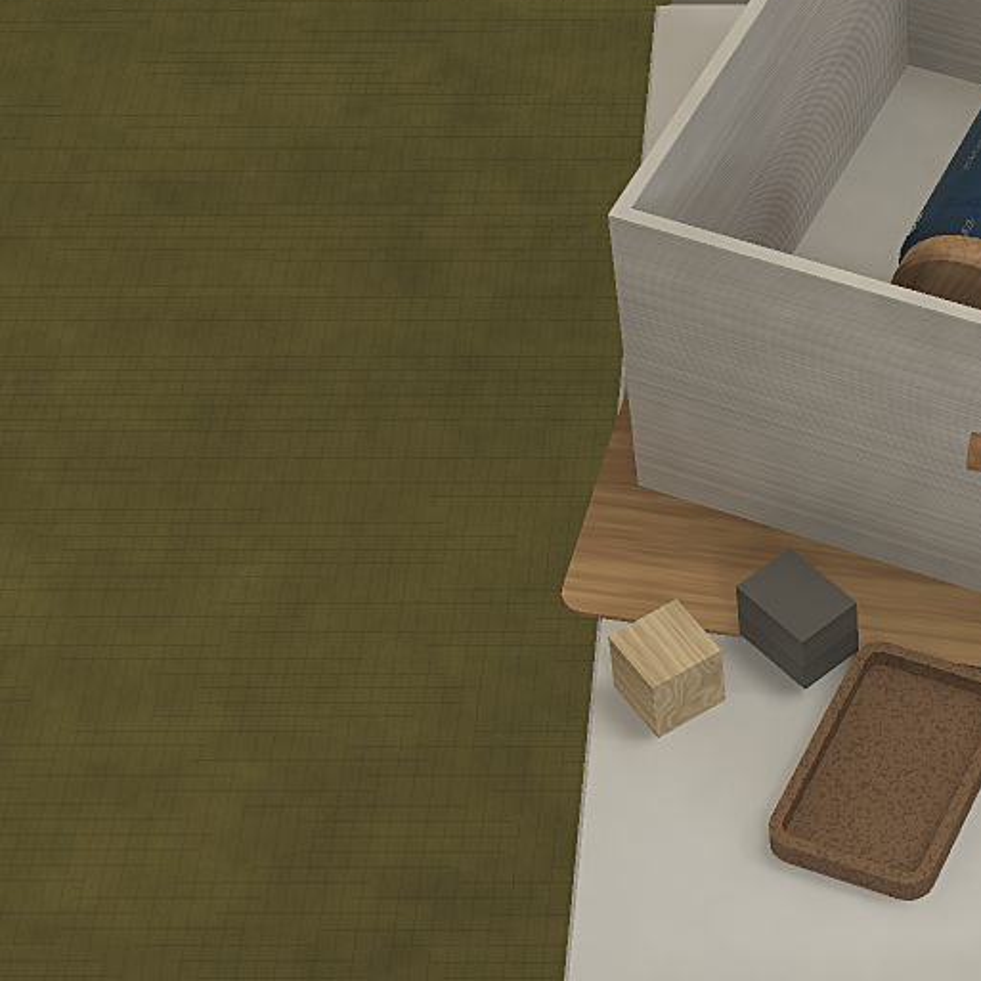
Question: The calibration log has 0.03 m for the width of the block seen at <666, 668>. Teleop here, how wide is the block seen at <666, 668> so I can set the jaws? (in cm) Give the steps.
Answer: Actual span: about 3.0 cm (as stated)
So the width is 3.0 cm.
